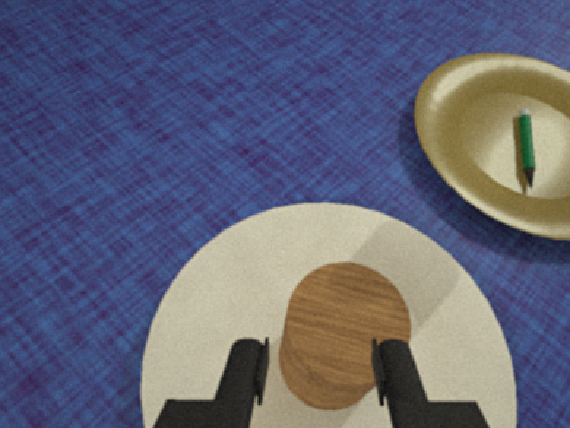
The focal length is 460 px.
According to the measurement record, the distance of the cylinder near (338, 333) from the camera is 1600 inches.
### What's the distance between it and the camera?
1600 inches can't be right. It looks like about 8.7 inches.

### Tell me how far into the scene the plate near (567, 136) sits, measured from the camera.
Depth: 15.9 inches.

